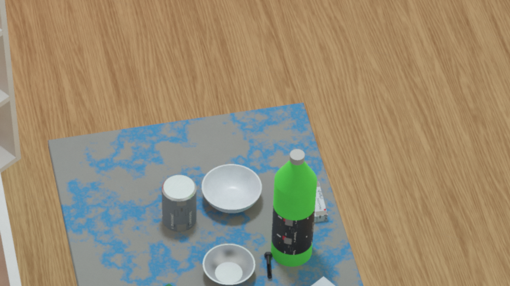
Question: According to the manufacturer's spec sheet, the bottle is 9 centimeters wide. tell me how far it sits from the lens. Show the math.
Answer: Real span ≈ 9.0 cm, as given
Edges: (273, 206), (314, 209)
Apparent span = √((314 - 273)² + (209 - 206)²) = 41 px
Focal length ≈ 1940 px
Depth = focal length · real span / apparent span = 1940 · 9.0 / 41 = 425.9 cm
